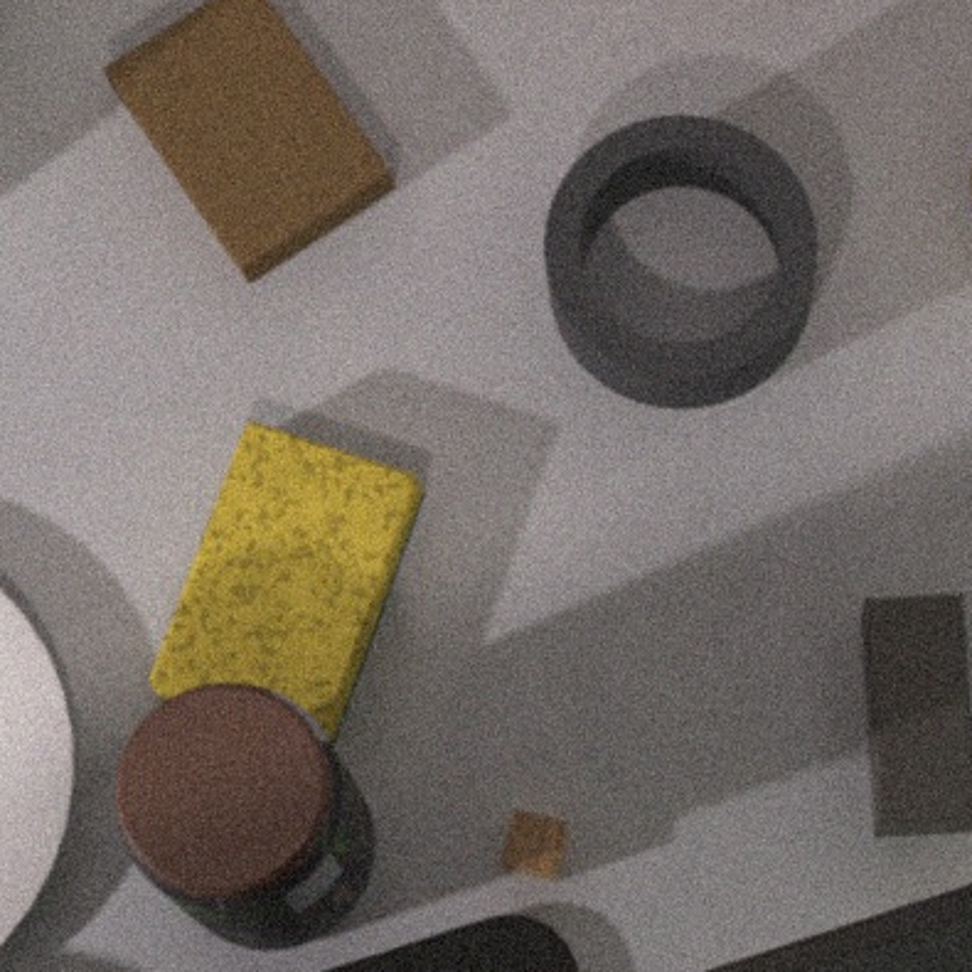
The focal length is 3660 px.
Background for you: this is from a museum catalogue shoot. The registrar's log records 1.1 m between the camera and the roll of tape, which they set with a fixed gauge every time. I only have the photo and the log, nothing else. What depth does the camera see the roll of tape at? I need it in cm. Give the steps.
Distance from the camera: about 110.0 cm (as stated)
Answer: 110.0 cm
